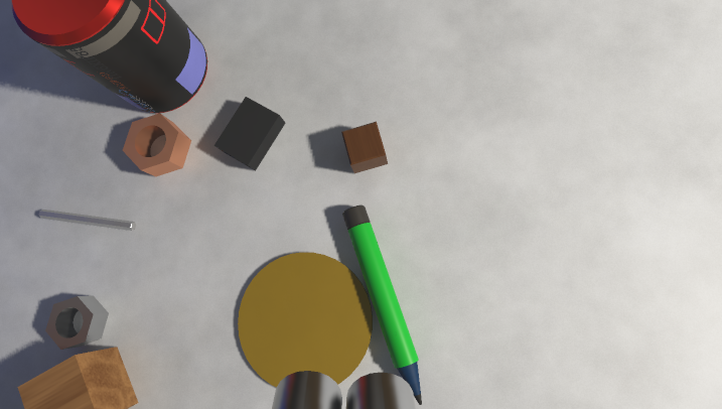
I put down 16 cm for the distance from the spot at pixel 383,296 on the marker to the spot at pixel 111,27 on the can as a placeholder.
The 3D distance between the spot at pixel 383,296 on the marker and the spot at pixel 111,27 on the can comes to 23 cm.
